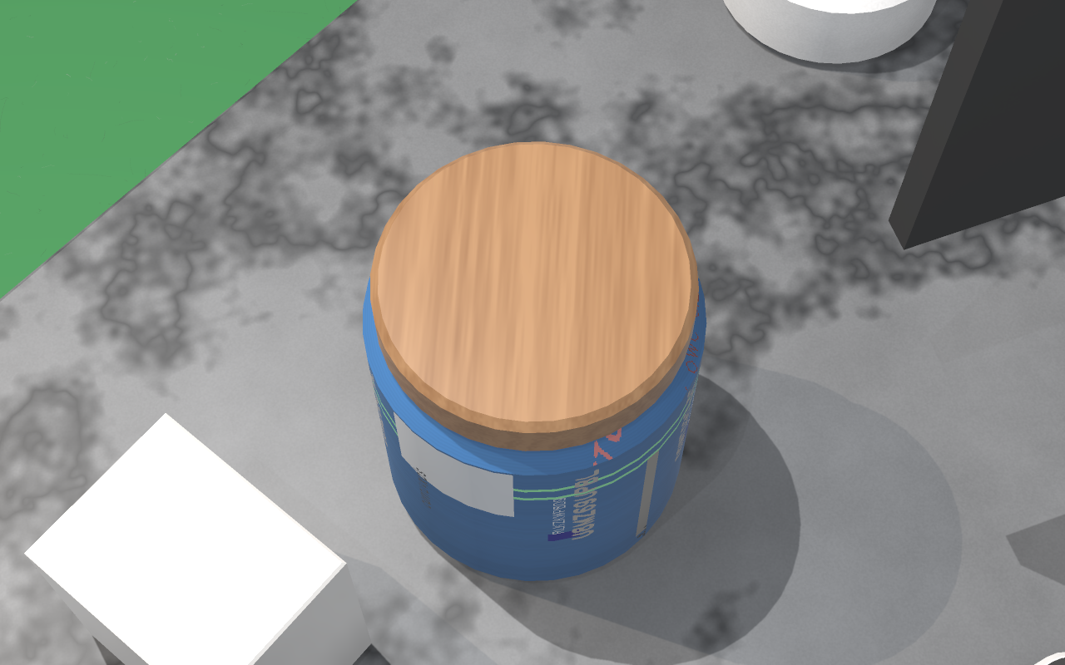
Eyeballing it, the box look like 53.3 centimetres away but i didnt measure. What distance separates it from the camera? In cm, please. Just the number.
41.8
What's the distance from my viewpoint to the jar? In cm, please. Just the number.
40.2
